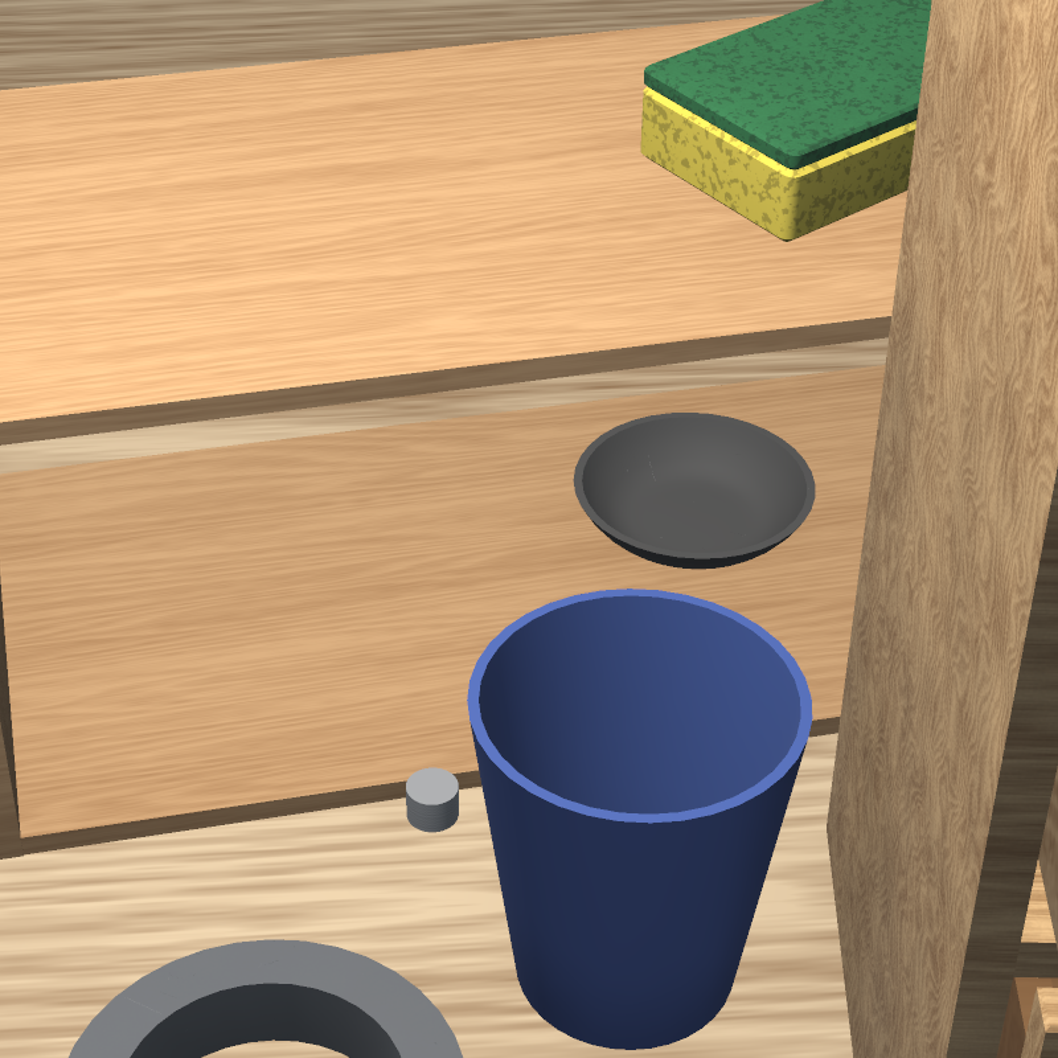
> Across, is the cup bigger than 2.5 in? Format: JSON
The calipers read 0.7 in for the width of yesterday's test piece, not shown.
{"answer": true}
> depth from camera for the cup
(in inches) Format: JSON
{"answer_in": 26.4}
